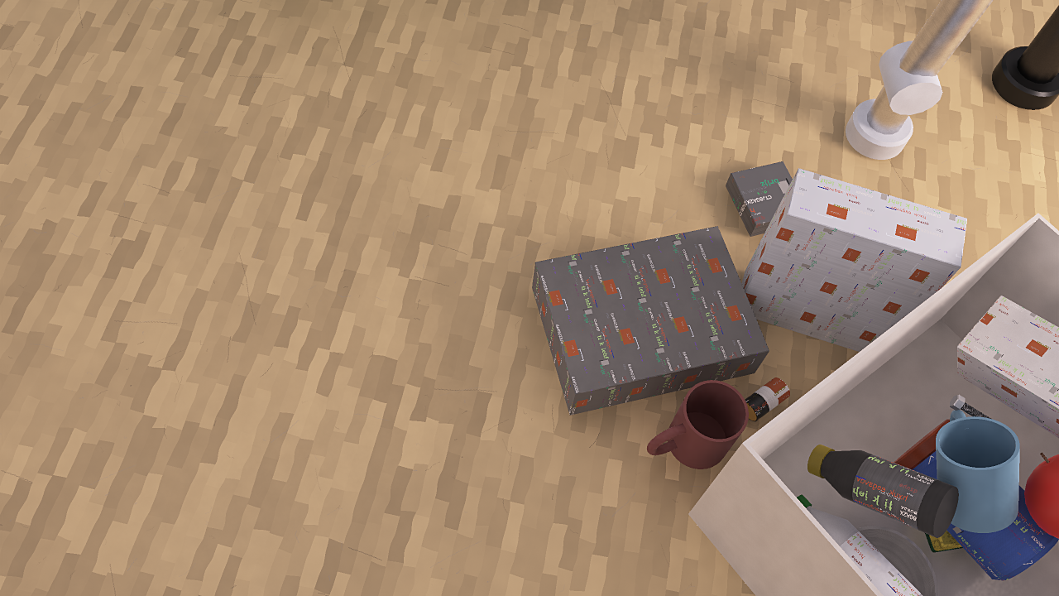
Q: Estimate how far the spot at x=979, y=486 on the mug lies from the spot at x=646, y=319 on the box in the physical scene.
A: 360 mm
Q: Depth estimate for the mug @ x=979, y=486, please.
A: 817 mm
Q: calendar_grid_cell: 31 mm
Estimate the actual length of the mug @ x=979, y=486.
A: 104 mm
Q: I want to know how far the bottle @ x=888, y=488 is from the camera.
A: 837 mm
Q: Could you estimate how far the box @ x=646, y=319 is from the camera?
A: 1015 mm
